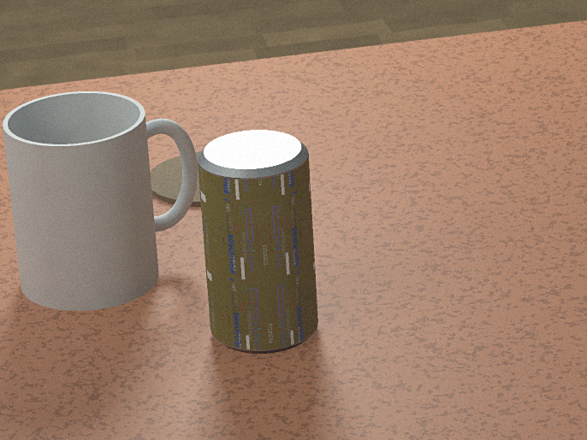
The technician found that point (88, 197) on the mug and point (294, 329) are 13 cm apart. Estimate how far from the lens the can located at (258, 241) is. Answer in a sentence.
It's 126 cm away.
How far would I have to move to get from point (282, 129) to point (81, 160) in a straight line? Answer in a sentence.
I get 27 cm.
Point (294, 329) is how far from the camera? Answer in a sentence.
That's 129 cm.
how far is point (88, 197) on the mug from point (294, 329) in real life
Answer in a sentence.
I get 13 cm.
